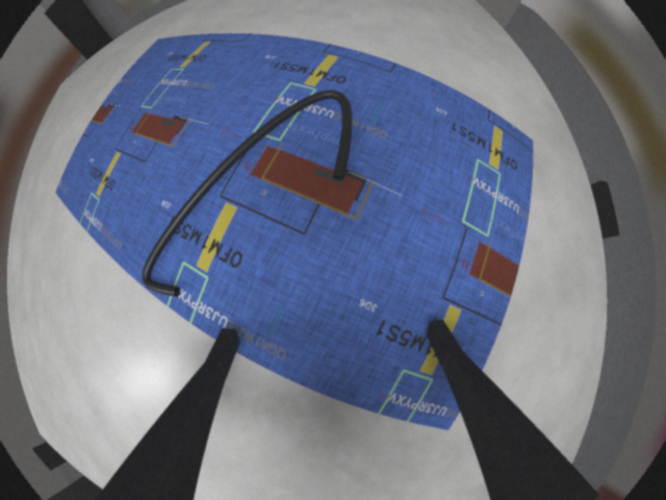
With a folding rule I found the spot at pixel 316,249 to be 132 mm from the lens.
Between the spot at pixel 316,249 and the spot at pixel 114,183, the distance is 189 mm.
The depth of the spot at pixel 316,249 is 132 mm.
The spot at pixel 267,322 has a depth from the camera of 127 mm.
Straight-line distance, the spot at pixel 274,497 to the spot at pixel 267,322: 150 mm.
